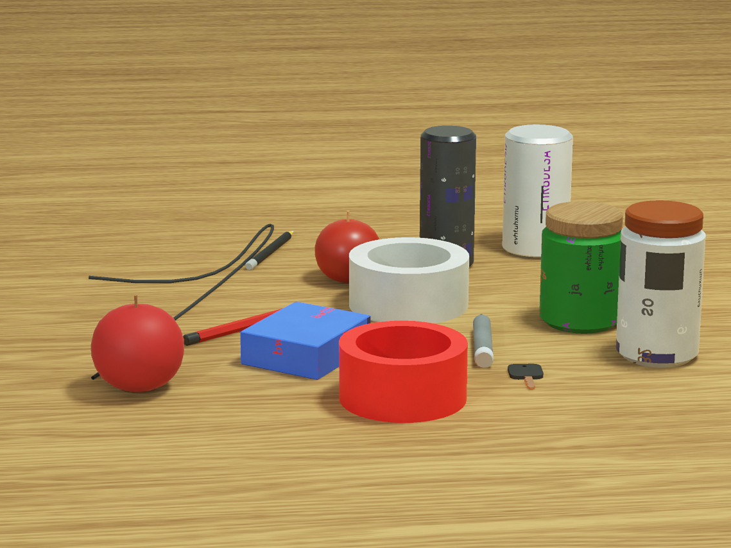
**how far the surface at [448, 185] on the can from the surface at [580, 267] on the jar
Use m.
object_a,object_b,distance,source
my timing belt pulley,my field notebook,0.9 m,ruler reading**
0.21 m

